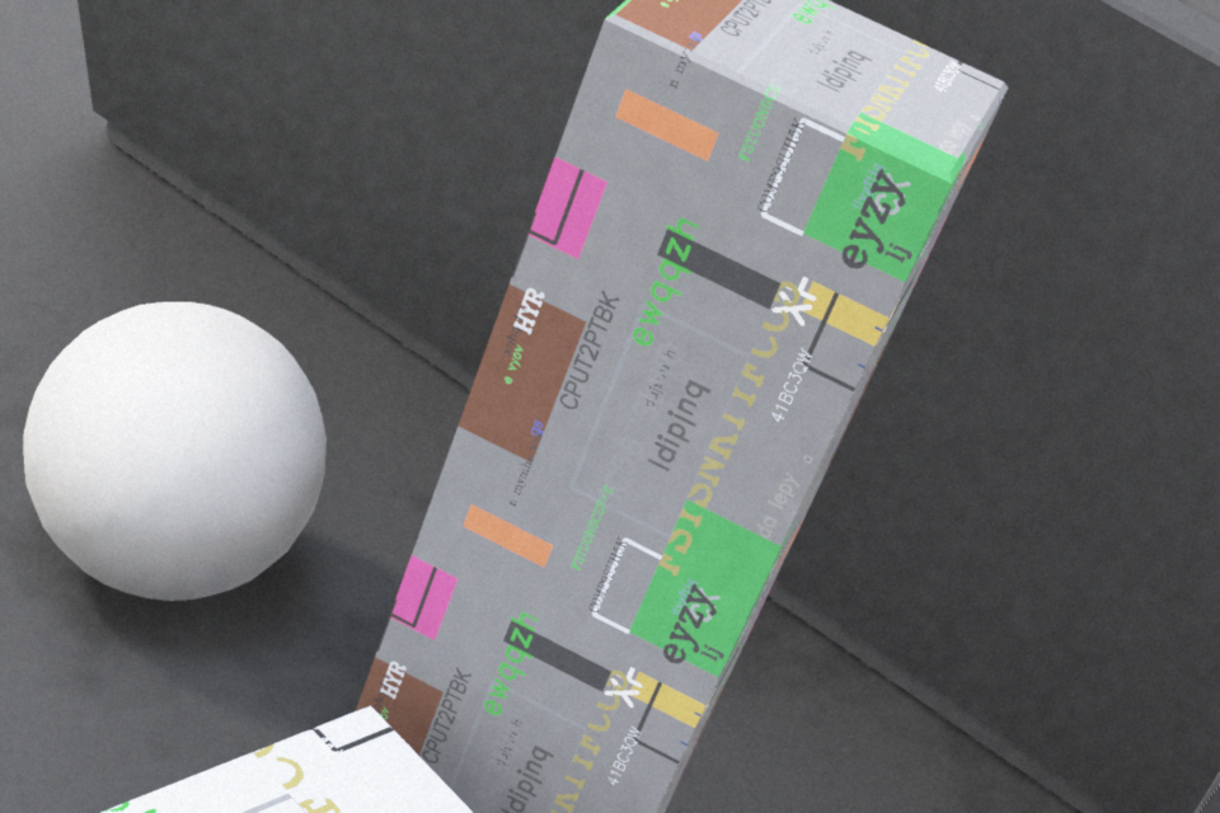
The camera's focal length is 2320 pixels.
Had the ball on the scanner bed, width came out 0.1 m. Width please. 0.1 m
